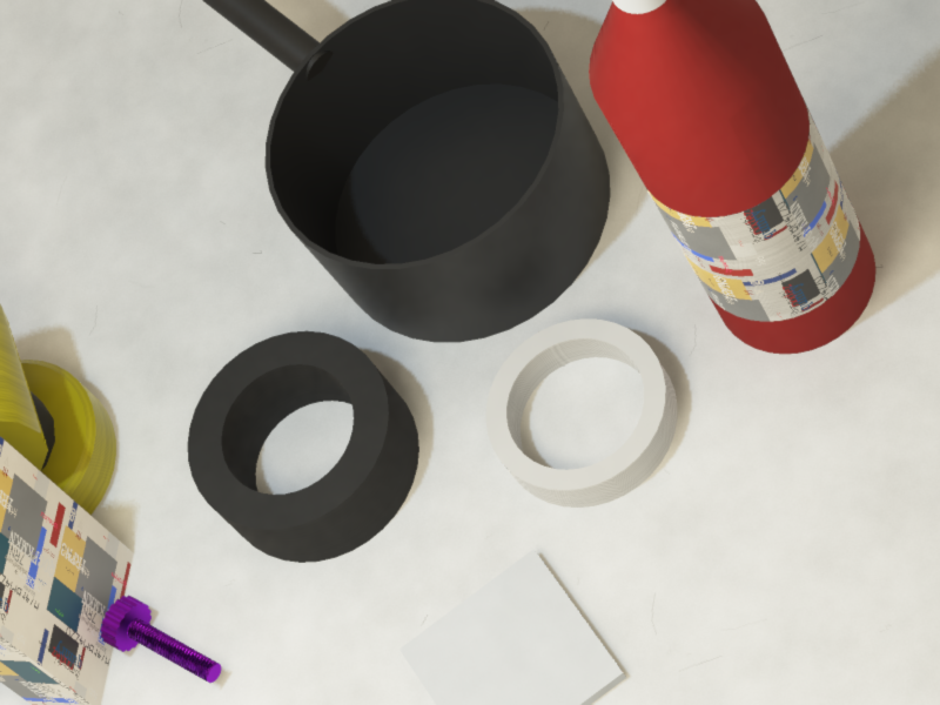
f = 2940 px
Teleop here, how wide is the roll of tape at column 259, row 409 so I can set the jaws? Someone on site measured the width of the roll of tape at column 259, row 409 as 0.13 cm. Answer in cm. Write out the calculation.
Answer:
0.13 cm can't be right, so I'll go by the picture.
Distance ≈ 158.5 cm
Edges: (224, 366), (384, 526)
Span in the image = sqrt((384 - 224)^2 + (526 - 366)^2) = 226 px
Real span = distance * span in the image / focal length = 158.5 * 226 / 2940 = 12.2 cm
